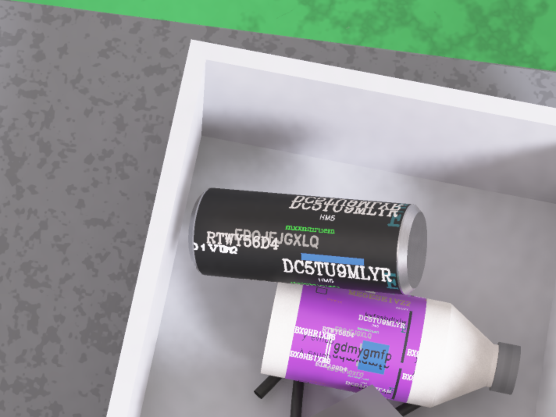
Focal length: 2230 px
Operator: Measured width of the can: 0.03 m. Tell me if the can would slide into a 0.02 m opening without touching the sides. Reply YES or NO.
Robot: NO.
